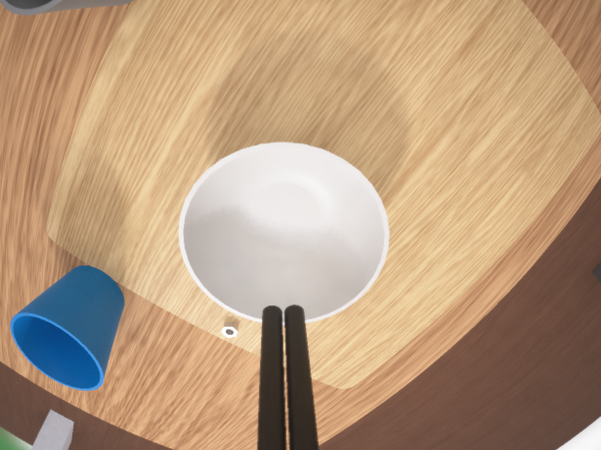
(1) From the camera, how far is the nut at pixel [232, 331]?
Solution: approximately 29.5 centimetres
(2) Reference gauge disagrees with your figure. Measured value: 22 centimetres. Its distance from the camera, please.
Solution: 22 centimetres
